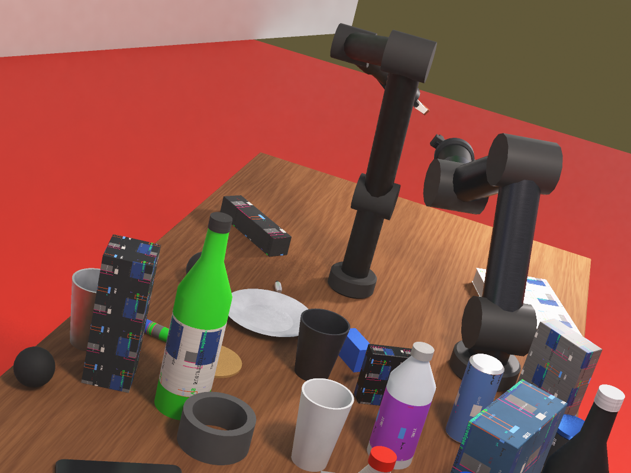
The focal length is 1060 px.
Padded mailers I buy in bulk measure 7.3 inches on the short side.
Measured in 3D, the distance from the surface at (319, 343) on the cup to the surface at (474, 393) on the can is 9.6 inches.
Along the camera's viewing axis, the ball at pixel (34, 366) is 56.4 inches out.
